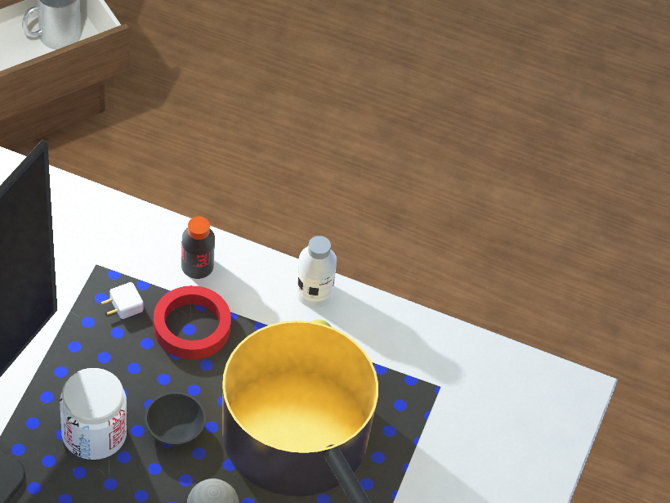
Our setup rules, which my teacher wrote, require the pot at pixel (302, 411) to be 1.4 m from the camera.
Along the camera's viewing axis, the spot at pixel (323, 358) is 2.76 m out.
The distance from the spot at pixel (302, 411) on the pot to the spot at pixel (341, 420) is 0.05 m.
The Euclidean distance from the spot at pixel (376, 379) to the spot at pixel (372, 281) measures 1.28 m.
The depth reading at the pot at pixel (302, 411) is 2.76 m.
